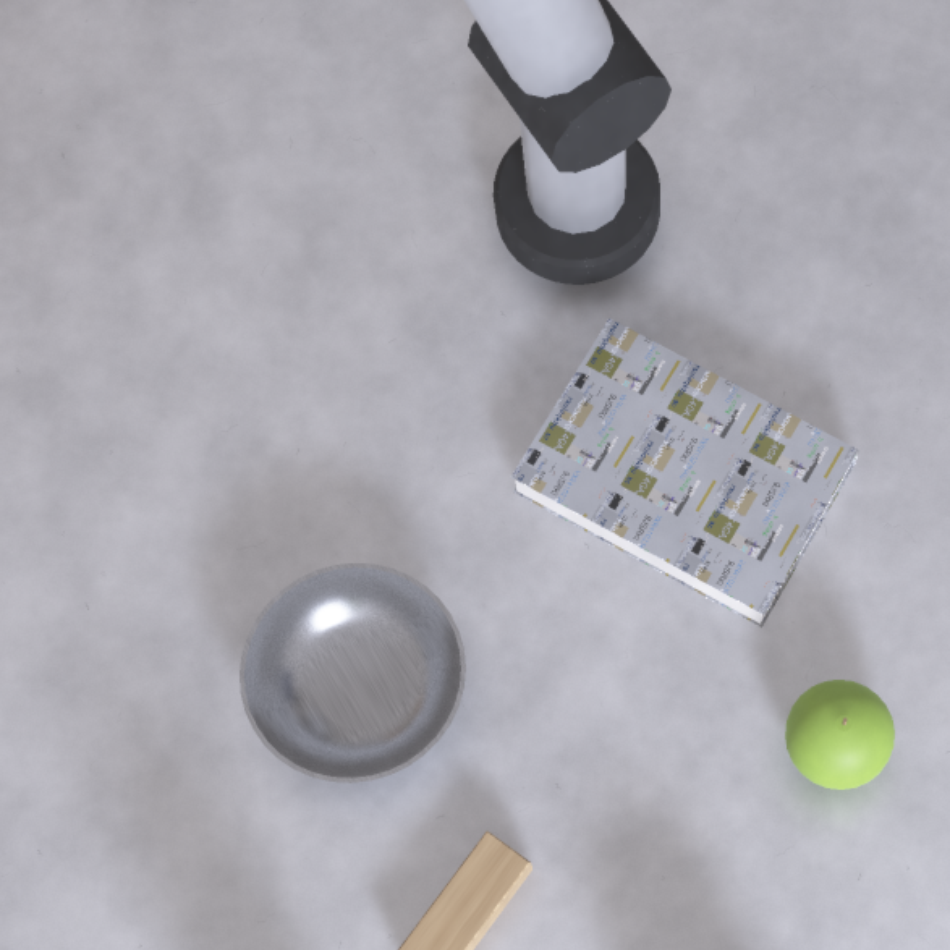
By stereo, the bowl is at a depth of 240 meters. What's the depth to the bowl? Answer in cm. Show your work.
240 meters can't be right, so I'll go by the picture.
Physical span ≈ 13.9 cm
Opposite edges: (272, 752), (432, 592)
Span in pixels = √((432 − 272)² + (752 − 592)²) = 226 px
Focal length ≈ 2300 px
Depth = focal length × physical span / span in pixels = 2300 × 13.9 / 226 = 141.5 cm
